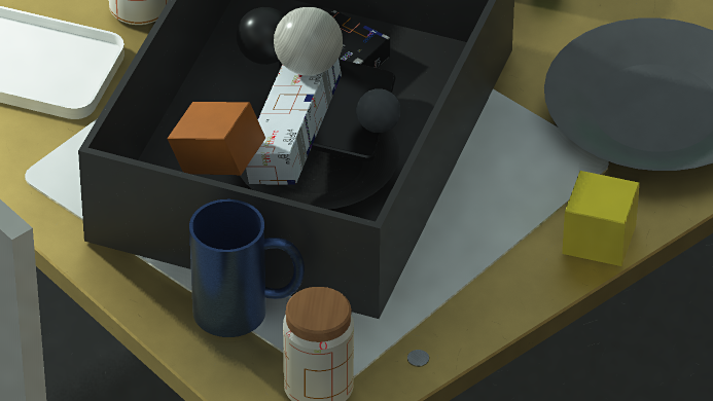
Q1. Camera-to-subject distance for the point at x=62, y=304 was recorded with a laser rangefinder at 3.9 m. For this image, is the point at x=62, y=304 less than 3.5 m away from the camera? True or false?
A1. False.

